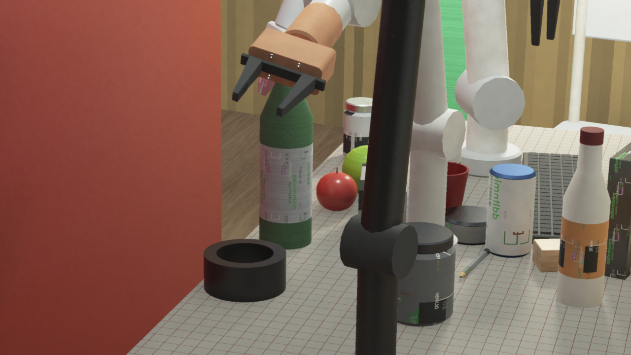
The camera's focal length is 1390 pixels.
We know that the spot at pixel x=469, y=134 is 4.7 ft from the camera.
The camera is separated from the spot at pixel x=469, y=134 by 4.7 ft.
